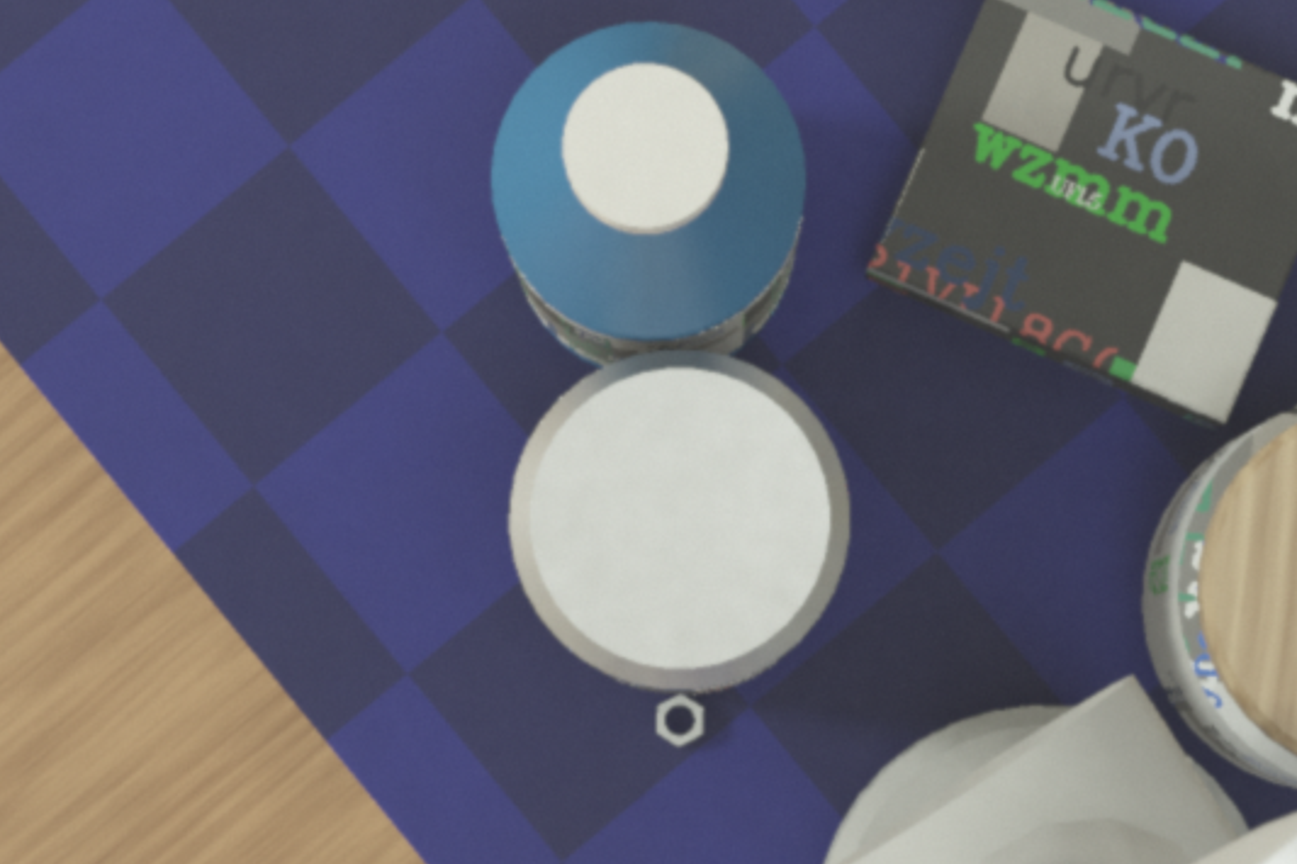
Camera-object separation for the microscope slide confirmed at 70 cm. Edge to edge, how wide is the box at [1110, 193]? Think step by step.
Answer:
Depth ≈ 113.2 cm
Endpoints: (936, 117), (1288, 271)
Apparent span = √((1288 - 936)² + (271 - 117)²) = 384 px
Focal length ≈ 5340 px
True span = depth · apparent span / focal length = 113.2 · 384 / 5340 = 8.1 cm
